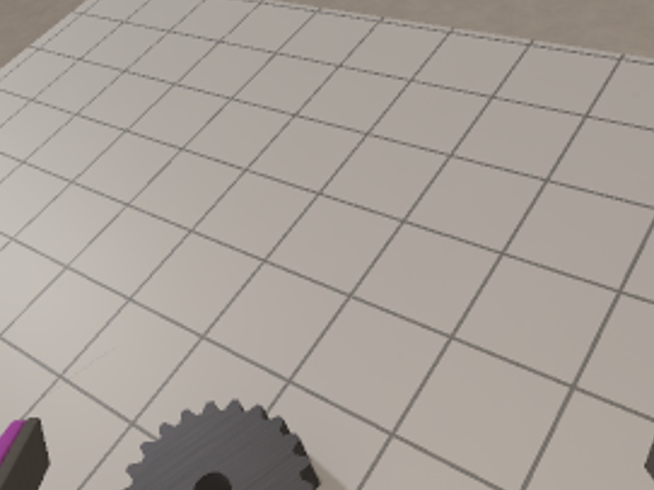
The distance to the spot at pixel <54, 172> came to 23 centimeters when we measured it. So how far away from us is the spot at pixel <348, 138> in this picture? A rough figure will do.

Approximately 21 centimeters.

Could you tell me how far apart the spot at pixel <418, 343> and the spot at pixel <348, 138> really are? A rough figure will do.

Approximately 8 centimeters.

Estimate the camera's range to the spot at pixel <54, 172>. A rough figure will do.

23 centimeters.

